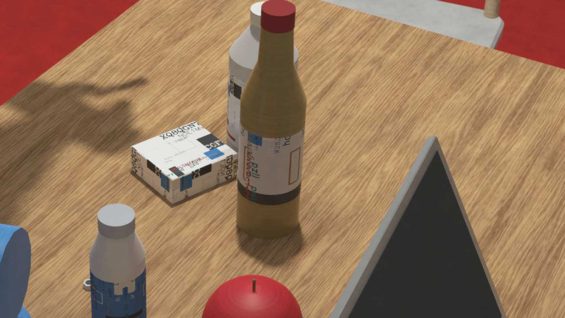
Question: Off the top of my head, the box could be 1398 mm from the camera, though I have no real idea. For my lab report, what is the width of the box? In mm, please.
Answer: 88

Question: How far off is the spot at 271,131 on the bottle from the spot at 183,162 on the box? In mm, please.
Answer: 148

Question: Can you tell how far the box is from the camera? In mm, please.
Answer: 1310

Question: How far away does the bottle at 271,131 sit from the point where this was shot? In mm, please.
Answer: 1194

